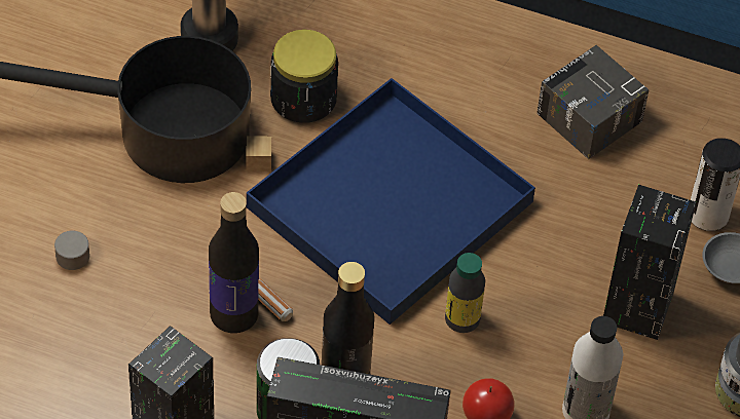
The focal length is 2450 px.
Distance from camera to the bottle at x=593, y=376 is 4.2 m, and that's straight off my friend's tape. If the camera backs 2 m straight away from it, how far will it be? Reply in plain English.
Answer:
Going by the figure you gave, it's 6.2 m.
